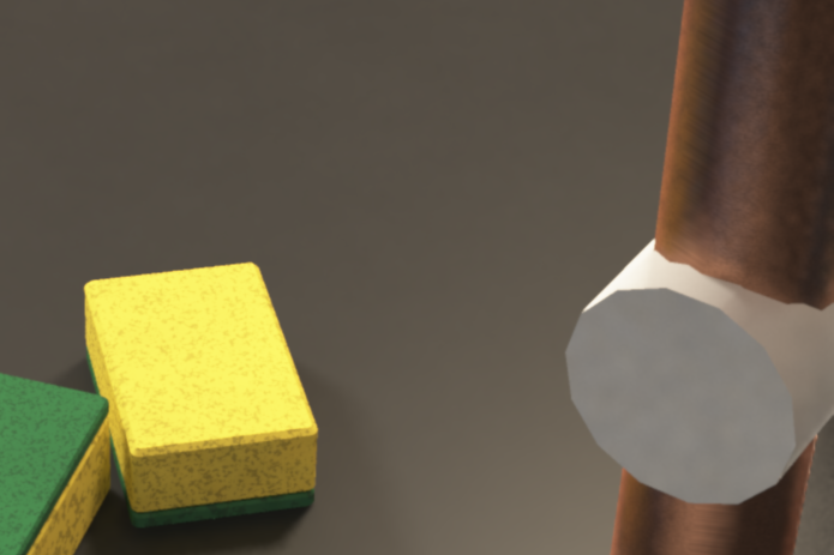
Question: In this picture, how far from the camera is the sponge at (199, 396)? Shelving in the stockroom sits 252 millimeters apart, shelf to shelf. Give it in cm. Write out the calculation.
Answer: True size ≈ 6.4 cm
Edges: (110, 405), (299, 380)
Apparent size = sqrt((299 - 110)^2 + (405 - 380)^2) = 191 px
Focal length ≈ 2650 px
Distance from the camera = focal length * true size / apparent size = 2650 * 6.4 / 191 = 88.8 cm
